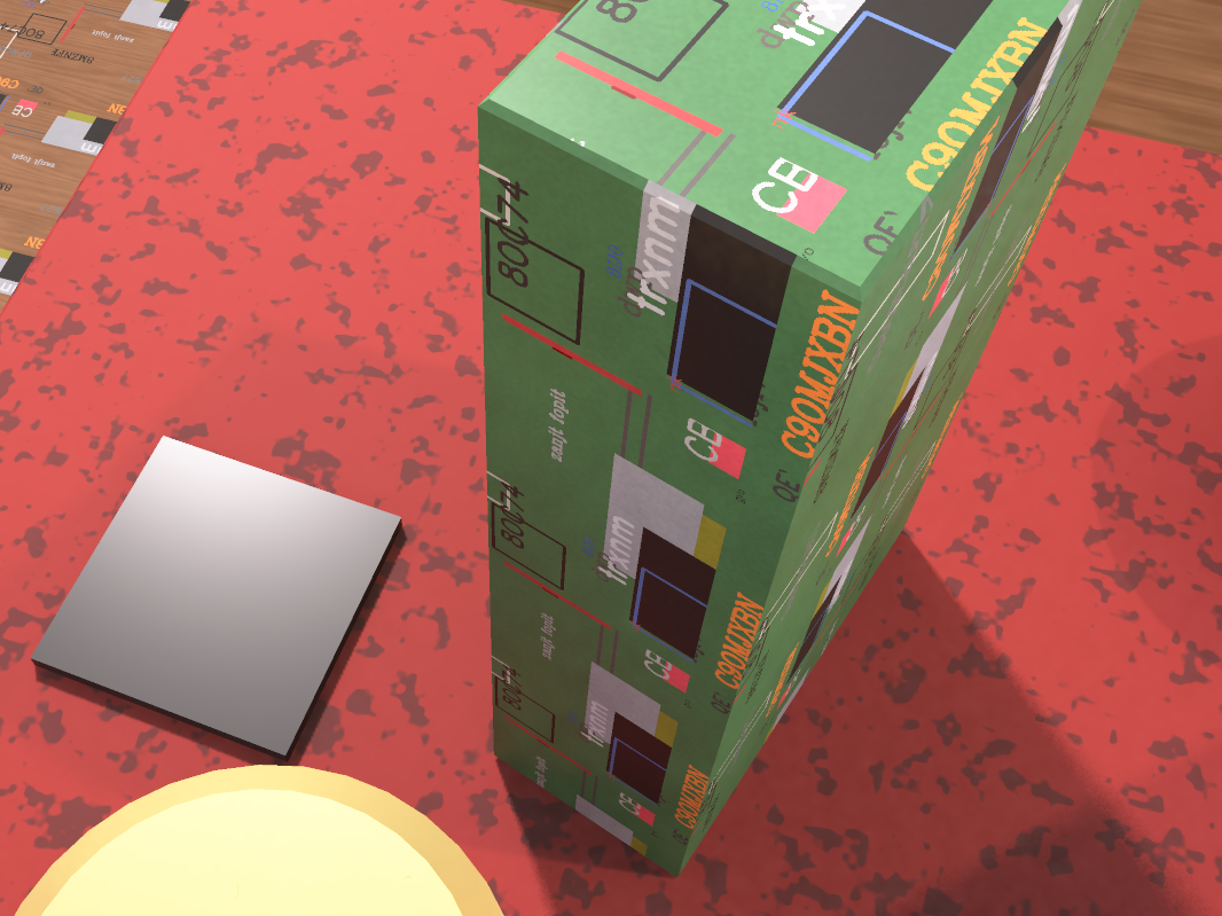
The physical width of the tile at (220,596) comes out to 57mm.
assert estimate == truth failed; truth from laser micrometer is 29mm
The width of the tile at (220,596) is 29mm.
